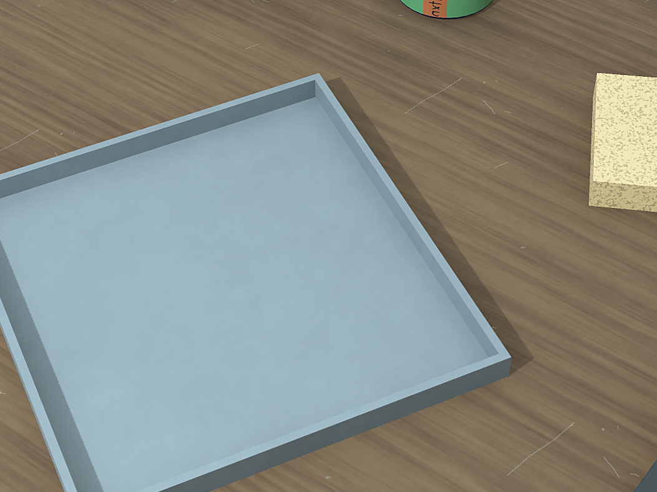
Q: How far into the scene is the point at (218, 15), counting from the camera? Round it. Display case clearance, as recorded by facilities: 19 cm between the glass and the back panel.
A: 121 cm
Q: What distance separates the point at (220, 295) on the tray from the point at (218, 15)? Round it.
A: 30 cm
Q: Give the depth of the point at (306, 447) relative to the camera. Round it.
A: 92 cm
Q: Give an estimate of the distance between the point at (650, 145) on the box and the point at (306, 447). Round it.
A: 35 cm
